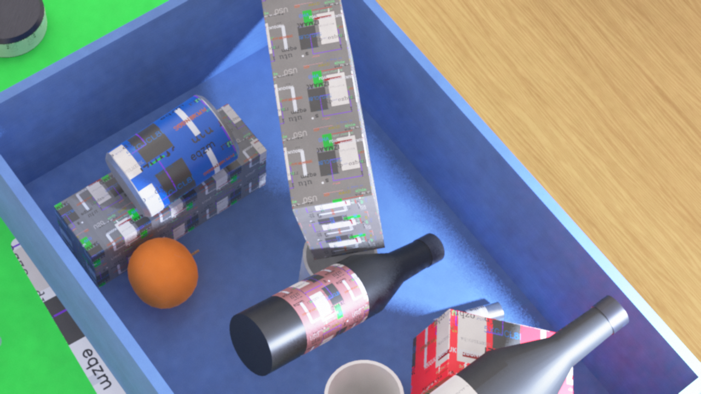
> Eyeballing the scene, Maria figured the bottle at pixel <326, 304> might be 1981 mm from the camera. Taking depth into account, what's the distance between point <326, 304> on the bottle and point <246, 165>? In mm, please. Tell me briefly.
Close to 211 mm.
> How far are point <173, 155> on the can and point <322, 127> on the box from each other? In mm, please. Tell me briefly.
167 mm or so.
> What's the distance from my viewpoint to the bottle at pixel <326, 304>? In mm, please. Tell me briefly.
Close to 1127 mm.
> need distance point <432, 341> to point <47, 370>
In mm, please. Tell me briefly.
Approximately 380 mm.
